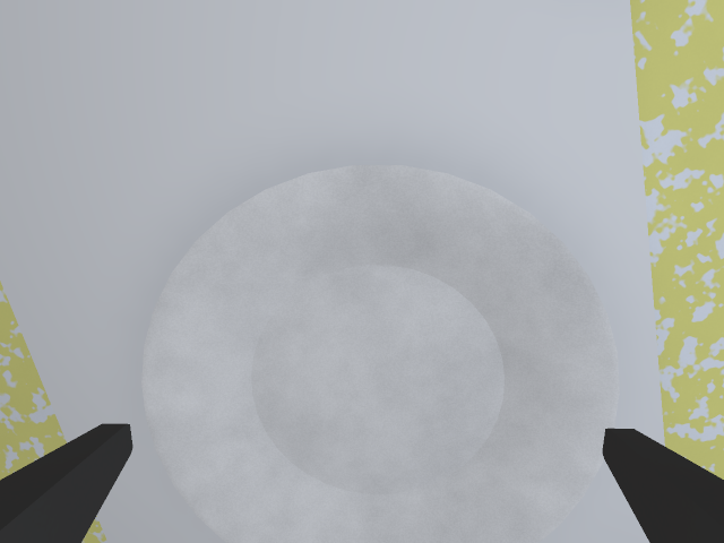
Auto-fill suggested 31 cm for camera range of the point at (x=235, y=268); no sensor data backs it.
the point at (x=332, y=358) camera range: 24.7 cm.
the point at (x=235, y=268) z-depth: 22.6 cm.
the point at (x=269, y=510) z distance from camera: 26 cm.
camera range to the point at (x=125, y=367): 25.7 cm.
